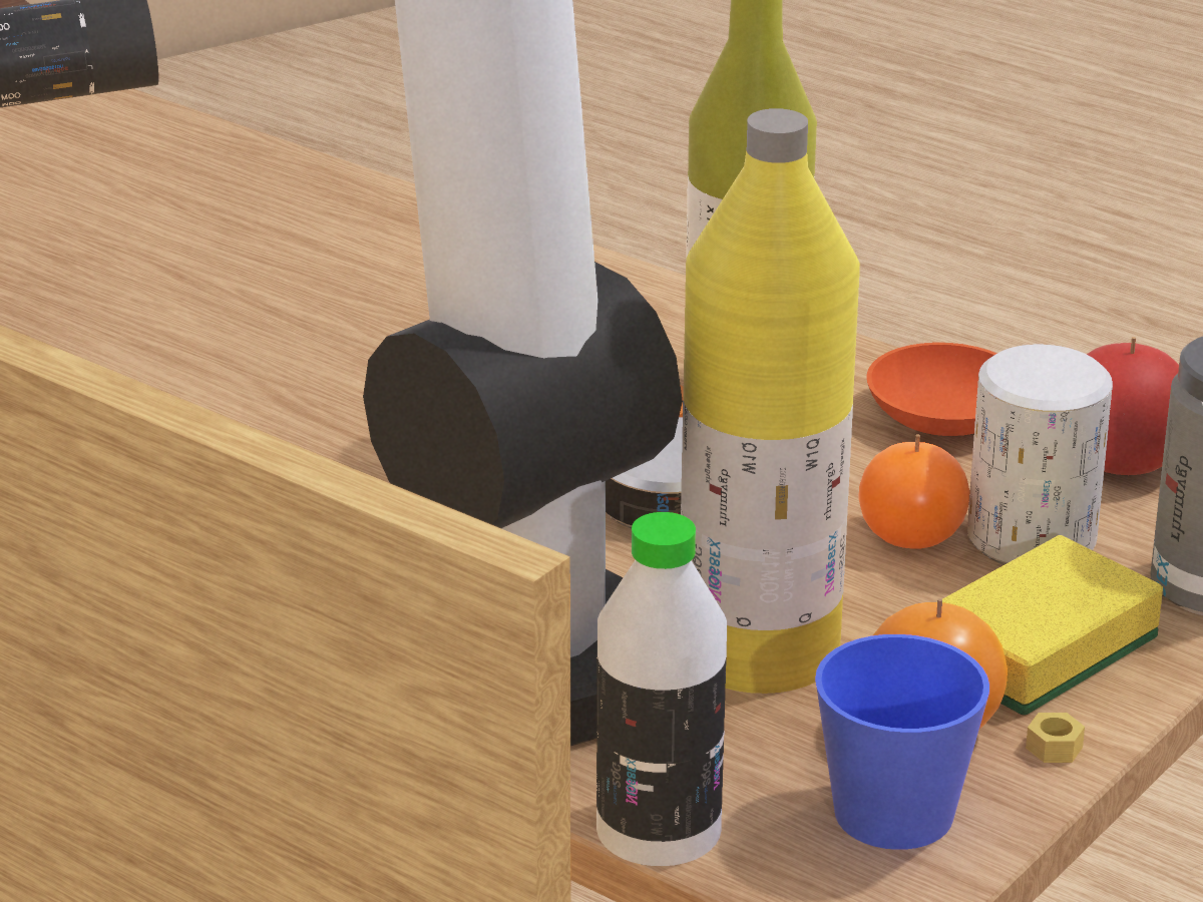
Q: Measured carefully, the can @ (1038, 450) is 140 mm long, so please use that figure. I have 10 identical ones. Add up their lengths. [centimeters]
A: 140
